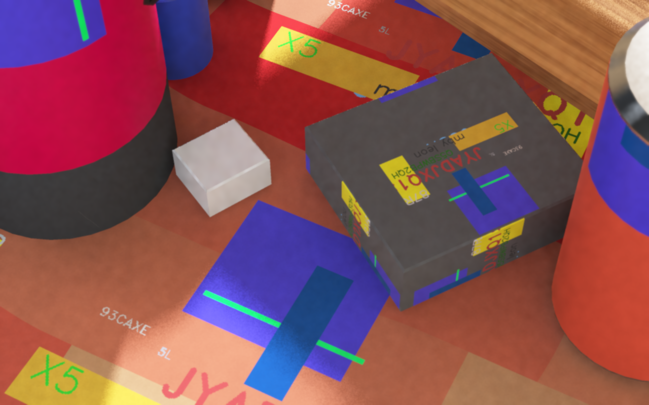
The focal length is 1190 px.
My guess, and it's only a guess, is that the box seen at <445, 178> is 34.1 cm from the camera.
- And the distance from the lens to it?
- That's 43.5 cm.
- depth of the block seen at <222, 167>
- Approximately 45.2 cm.
